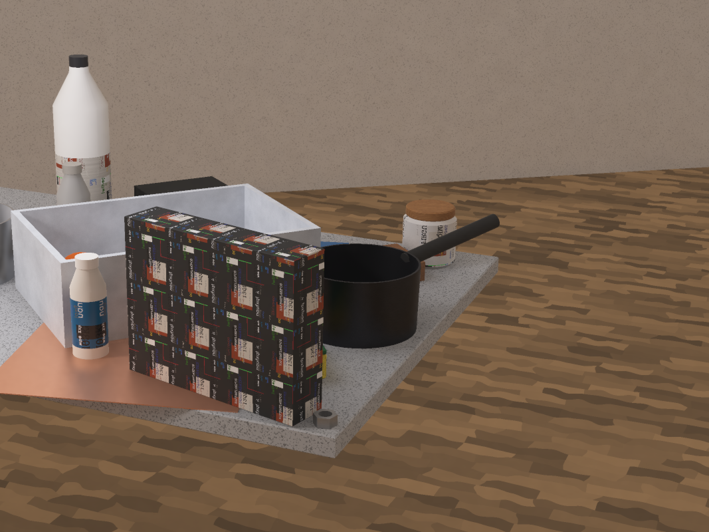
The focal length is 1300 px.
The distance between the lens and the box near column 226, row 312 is 154 cm.
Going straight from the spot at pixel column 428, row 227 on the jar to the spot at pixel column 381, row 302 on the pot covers 33 cm.
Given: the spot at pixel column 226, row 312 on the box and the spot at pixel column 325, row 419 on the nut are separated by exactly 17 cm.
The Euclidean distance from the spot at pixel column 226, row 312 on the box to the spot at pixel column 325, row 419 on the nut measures 17 cm.
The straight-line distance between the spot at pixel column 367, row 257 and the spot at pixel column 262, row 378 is 40 cm.
